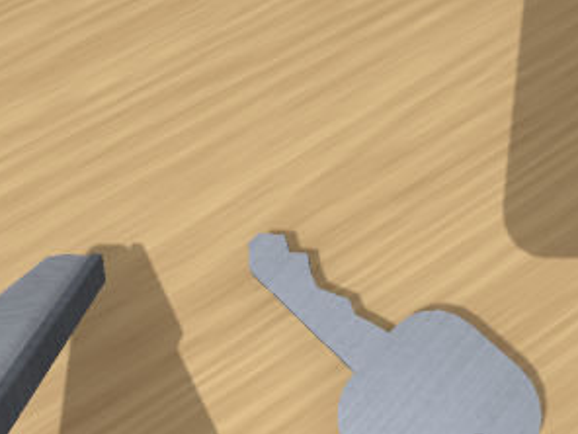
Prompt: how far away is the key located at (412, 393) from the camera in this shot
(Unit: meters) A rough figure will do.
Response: The camera is 0.1 meters from the key located at (412, 393).

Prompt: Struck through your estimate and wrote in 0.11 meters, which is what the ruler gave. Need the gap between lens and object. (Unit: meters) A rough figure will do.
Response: 0.11 meters.

